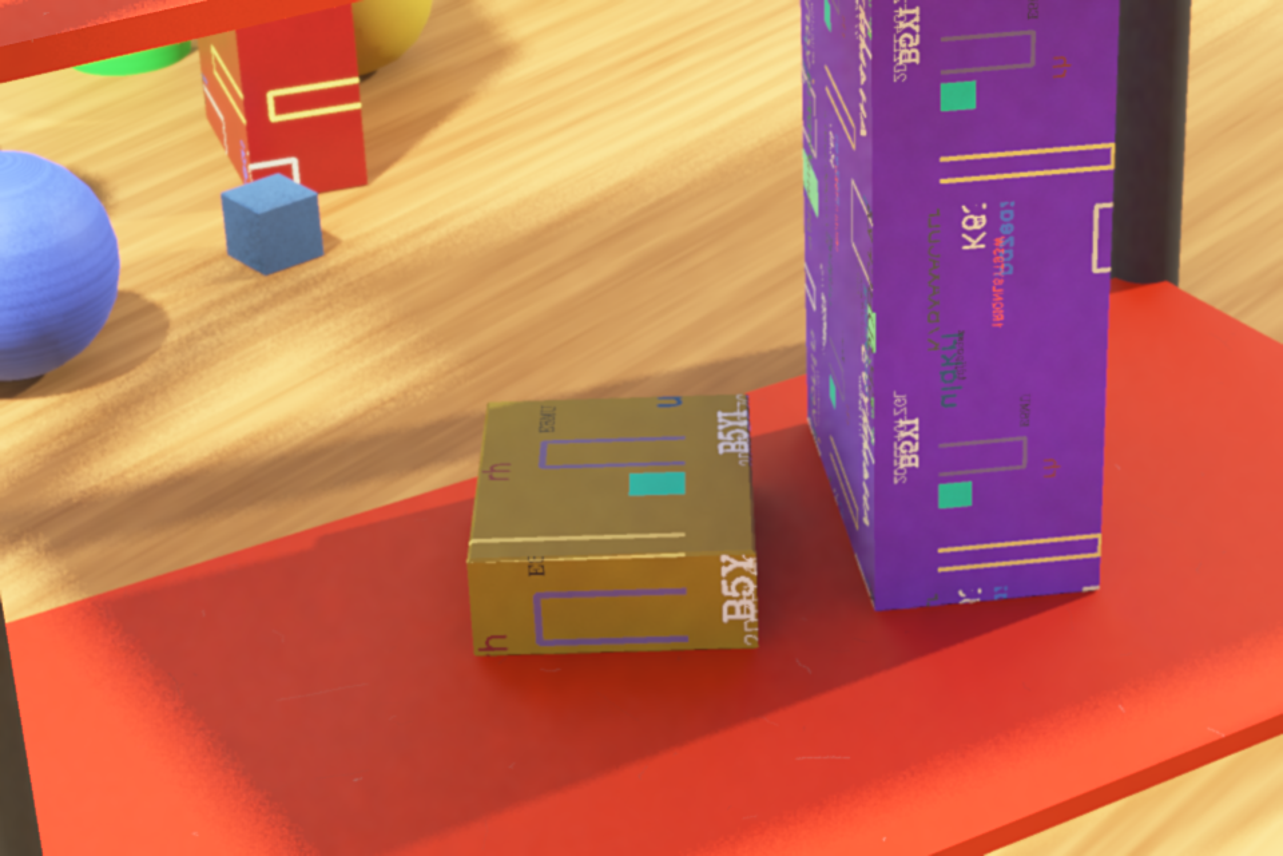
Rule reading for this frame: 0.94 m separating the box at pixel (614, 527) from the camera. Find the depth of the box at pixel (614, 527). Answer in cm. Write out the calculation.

Depth: about 94.0 cm, as given
There's nothing to calculate: the depth is 94.0 cm.
